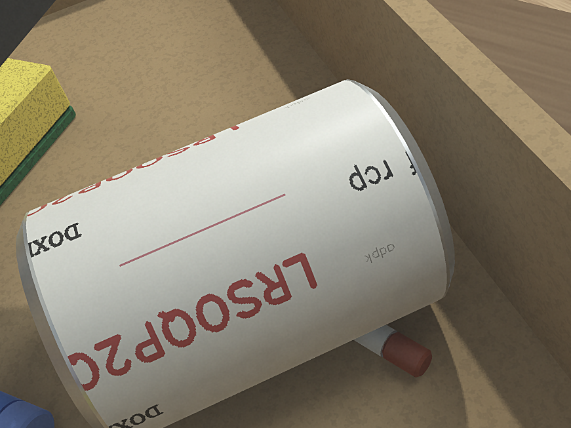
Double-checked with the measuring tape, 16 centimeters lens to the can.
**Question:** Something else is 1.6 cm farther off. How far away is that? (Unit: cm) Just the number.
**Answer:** 17.6

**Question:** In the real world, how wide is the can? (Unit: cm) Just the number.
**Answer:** 6.1

